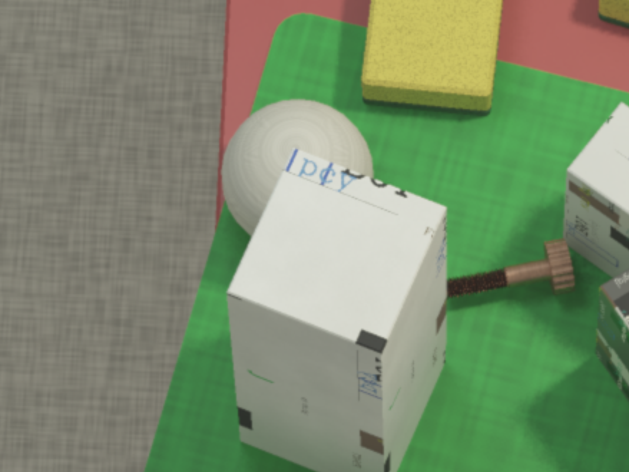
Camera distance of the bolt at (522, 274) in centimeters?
about 276 centimeters
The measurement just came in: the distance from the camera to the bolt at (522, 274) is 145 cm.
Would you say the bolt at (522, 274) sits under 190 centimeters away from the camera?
yes
